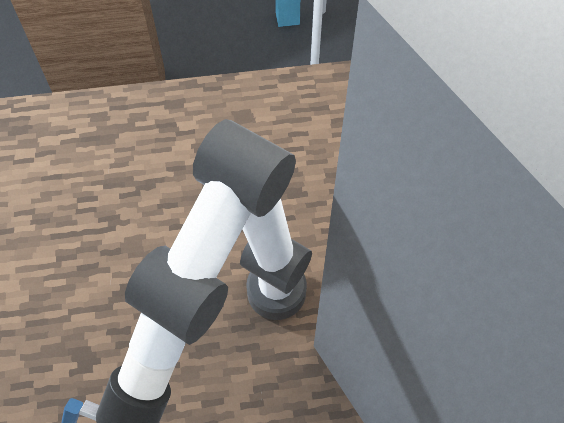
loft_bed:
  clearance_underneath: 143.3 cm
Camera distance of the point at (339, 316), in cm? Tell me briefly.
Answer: Somewhere near 75.4 cm.
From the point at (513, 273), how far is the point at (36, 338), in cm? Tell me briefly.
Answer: Looks like 75.1 cm.
